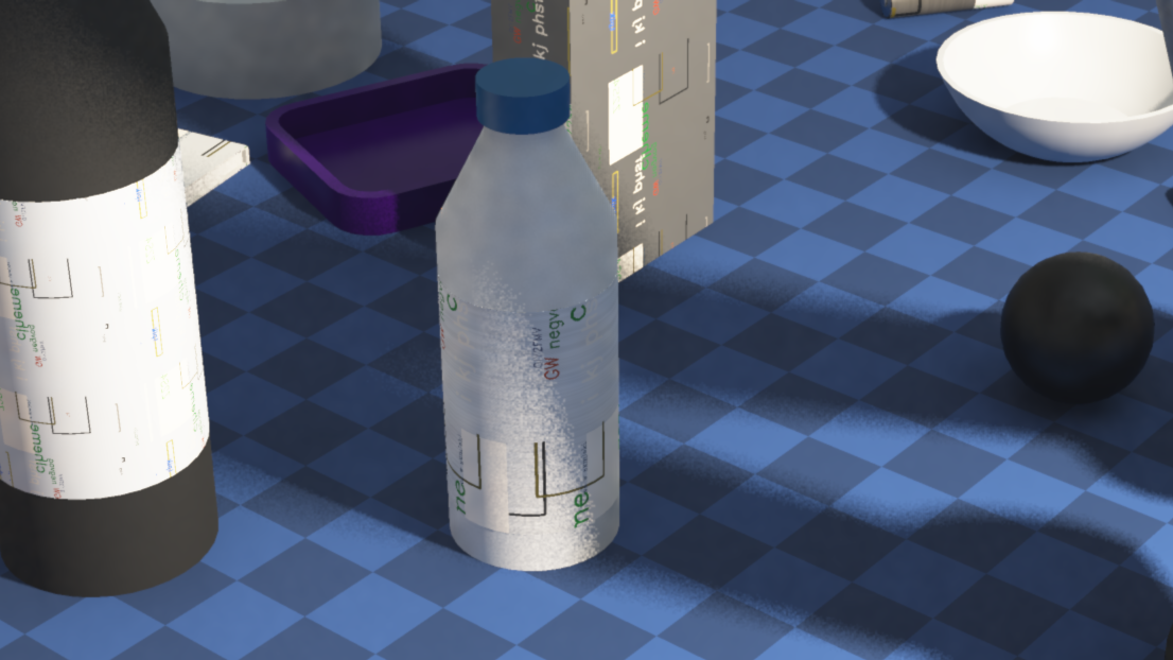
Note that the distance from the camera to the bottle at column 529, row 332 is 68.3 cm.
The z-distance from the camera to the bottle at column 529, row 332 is 68.3 cm.
